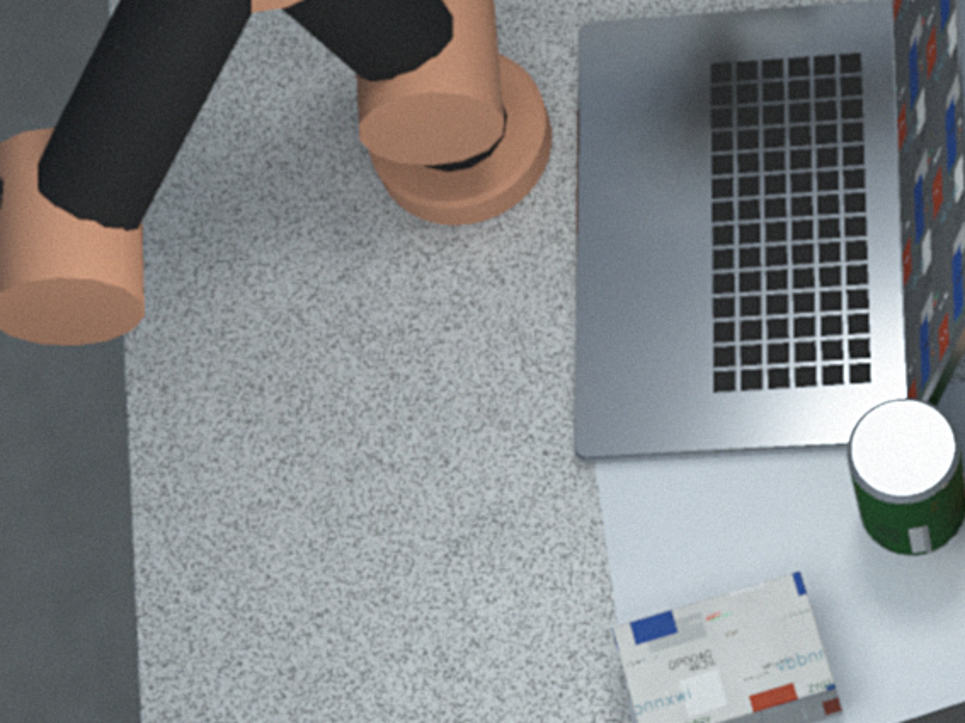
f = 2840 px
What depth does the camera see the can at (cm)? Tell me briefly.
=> Looks like 184 cm.
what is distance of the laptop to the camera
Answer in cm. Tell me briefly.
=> 203 cm.
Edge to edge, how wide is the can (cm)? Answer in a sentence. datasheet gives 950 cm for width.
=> I think there's been a mix-up: it looks like 7 cm, not 950 cm.
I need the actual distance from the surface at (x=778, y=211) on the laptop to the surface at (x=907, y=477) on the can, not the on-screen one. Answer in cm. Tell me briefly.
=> Straight line: 28 cm.
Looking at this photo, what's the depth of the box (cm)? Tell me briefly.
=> Roughly 186 cm.
